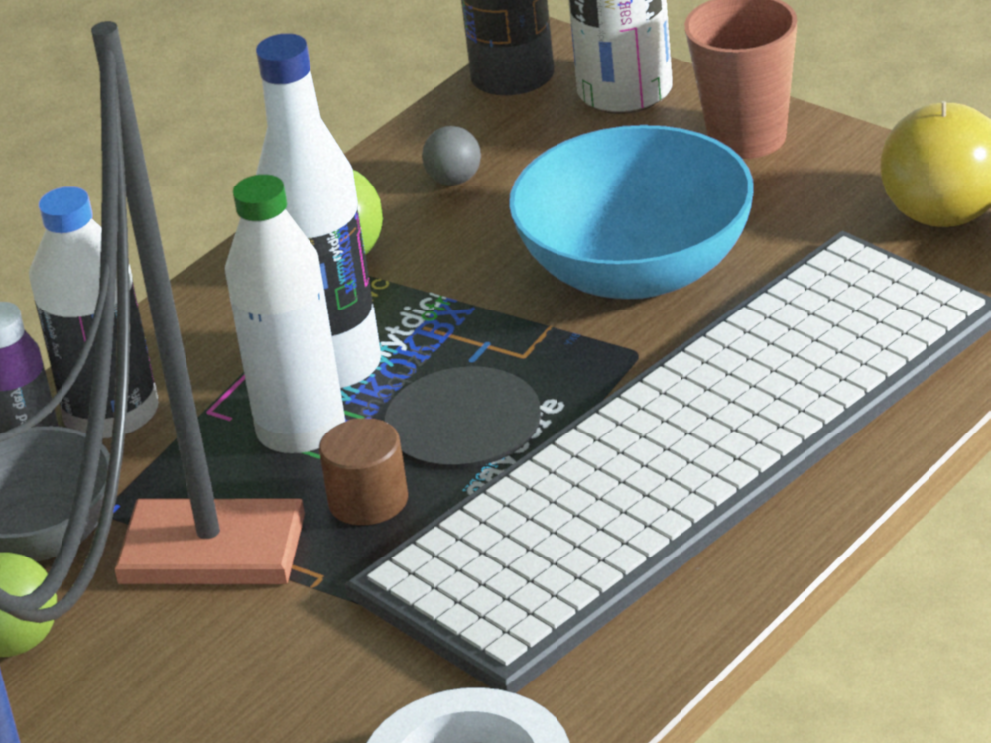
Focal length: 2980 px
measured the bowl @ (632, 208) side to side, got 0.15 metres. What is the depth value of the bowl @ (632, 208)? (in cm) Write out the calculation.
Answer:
Actual size = 15.0 cm (your figure)
Opposite edges: (511, 212), (748, 212)
Size in pixels = 748 - 511 = 237 px
Distance from the camera = focal length * actual size / size in pixels = 2980 * 15.0 / 237 = 188.6 cm
